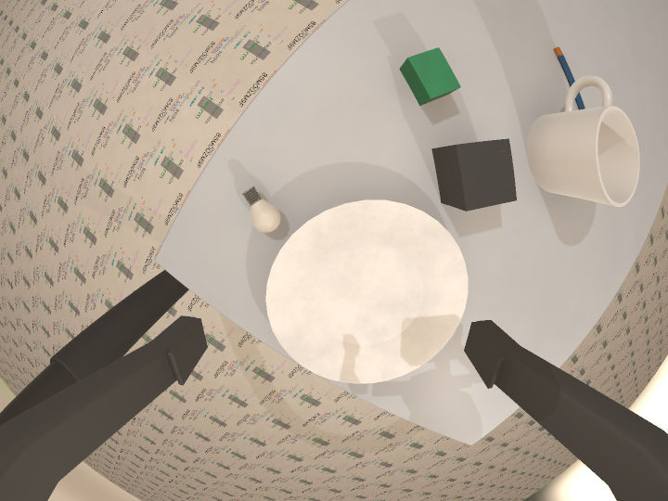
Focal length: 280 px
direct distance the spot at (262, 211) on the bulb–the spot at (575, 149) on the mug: 24.8 cm.
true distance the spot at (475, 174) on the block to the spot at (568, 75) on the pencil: 20.1 cm.
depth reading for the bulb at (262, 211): 19.8 cm.
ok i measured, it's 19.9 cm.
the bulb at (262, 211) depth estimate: 19.9 cm.
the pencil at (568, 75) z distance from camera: 17.4 cm.
